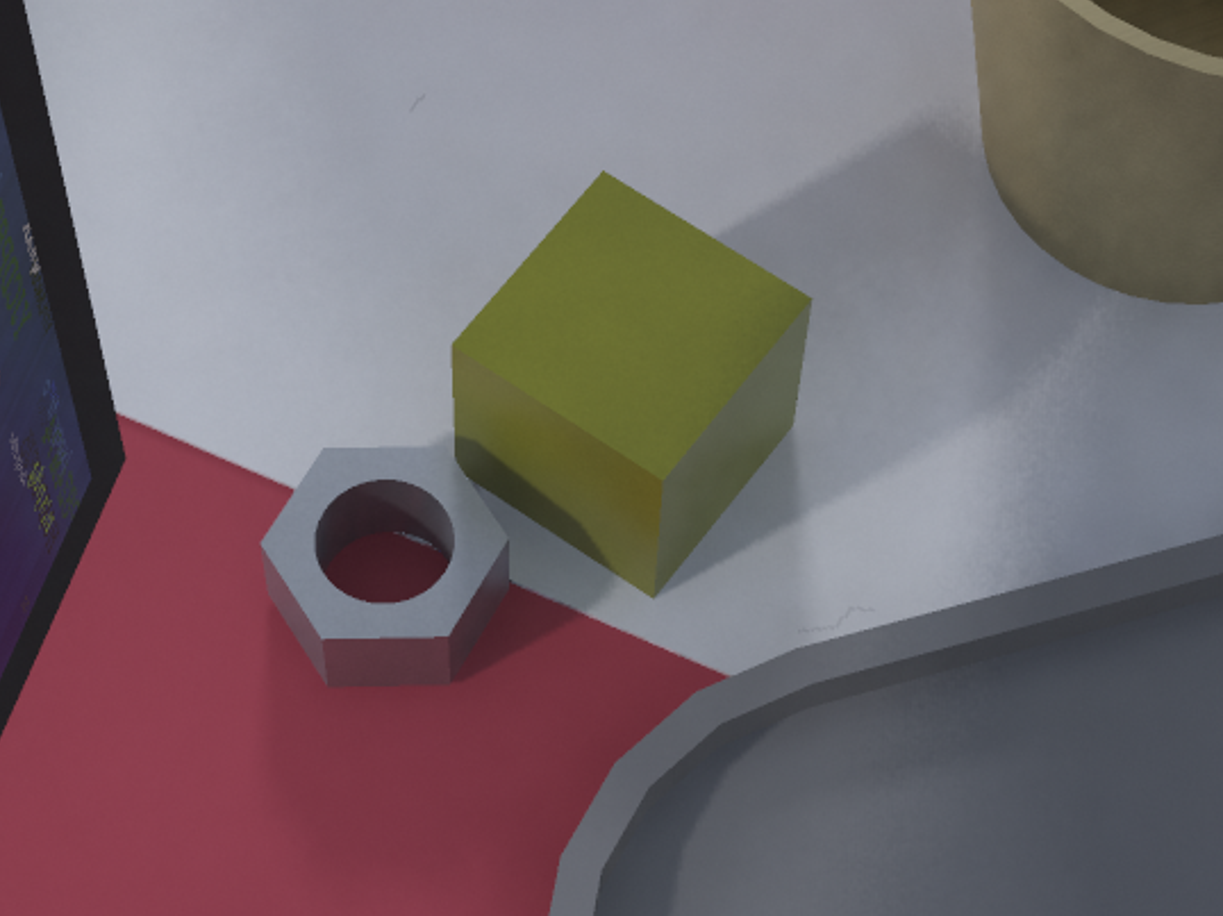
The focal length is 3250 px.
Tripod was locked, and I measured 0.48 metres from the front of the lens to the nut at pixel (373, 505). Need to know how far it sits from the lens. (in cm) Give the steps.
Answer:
Depth = 48.0 cm (from the question)
No estimate is needed, so the answer is 48.0 cm.
